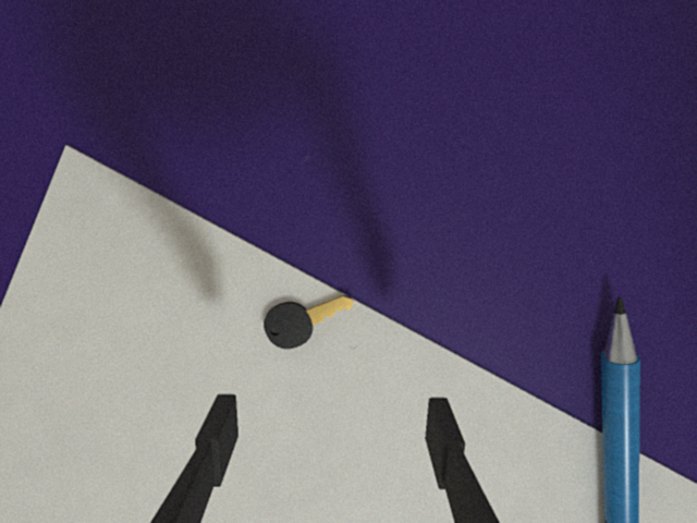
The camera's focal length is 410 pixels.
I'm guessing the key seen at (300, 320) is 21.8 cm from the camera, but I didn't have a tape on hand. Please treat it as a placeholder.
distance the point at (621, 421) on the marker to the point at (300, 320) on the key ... 15.5 cm
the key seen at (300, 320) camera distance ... 18 cm
